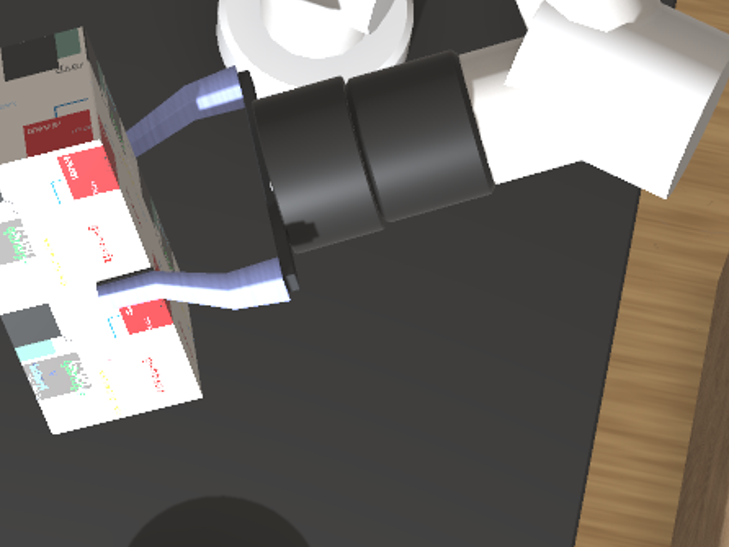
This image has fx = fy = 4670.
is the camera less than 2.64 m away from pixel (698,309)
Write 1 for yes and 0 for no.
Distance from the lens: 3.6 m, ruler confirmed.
0

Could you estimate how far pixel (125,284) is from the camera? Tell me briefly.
Measured from the camera, pixel (125,284) is 2.43 m away.

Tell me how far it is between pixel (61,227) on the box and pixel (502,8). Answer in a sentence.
In the real scene, pixel (61,227) on the box and pixel (502,8) are separated by 0.59 m, point to point.

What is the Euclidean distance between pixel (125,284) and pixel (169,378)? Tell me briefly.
The straight-line distance between pixel (125,284) and pixel (169,378) is 0.09 m.

